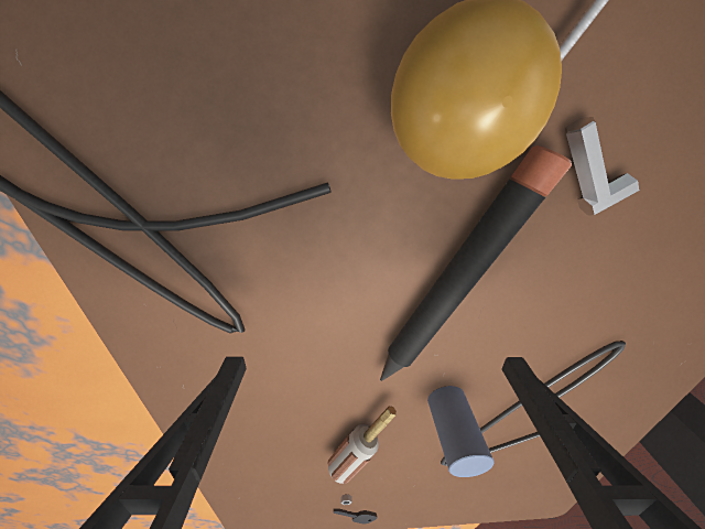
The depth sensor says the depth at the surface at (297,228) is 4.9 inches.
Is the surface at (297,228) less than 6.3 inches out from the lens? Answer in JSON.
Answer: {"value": true}
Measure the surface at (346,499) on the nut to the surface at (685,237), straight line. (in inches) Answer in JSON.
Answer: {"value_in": 12.7}
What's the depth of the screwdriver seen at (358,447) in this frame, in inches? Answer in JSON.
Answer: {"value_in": 7.5}
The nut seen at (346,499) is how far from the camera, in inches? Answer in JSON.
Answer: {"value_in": 10.5}
